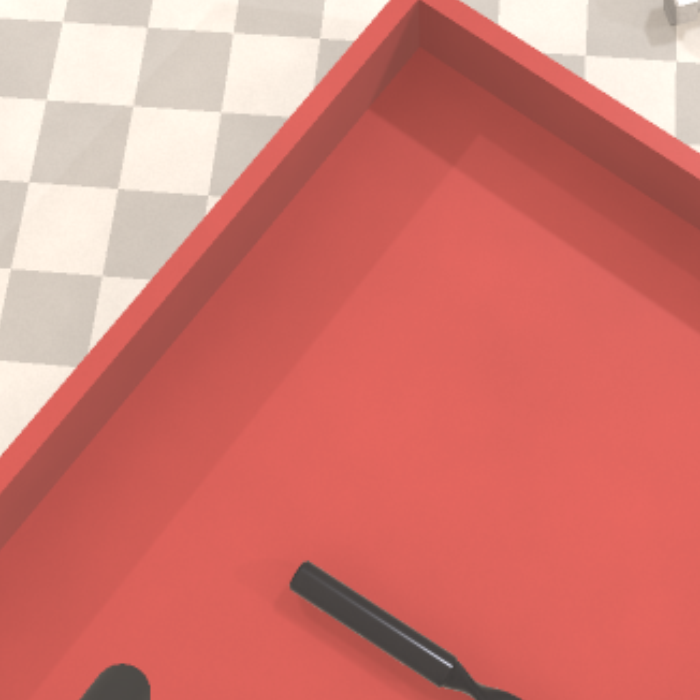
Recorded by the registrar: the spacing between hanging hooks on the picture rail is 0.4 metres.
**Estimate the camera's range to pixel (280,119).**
~0.265 metres.

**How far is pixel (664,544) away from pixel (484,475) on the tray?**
~0.043 metres.

